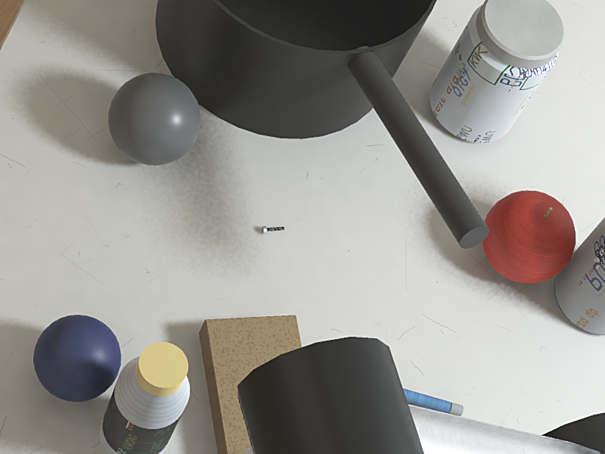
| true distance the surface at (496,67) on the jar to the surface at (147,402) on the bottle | 0.38 metres |
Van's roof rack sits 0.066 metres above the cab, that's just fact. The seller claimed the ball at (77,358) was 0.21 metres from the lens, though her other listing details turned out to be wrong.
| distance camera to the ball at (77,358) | 0.933 metres |
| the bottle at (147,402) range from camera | 0.888 metres |
